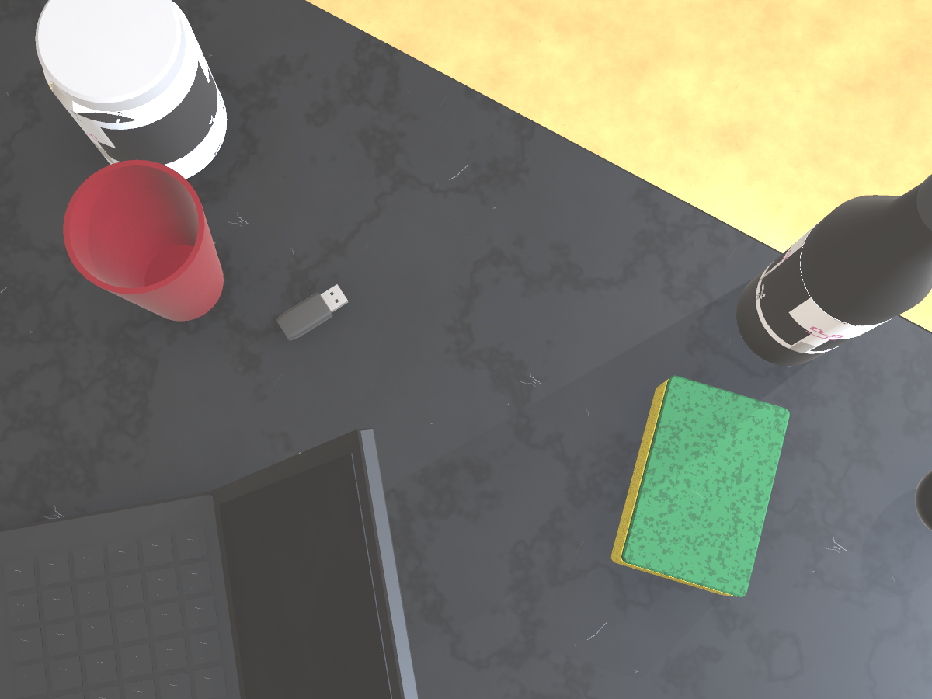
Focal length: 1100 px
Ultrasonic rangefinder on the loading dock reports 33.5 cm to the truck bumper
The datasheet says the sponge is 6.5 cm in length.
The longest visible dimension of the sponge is 6.5 cm.
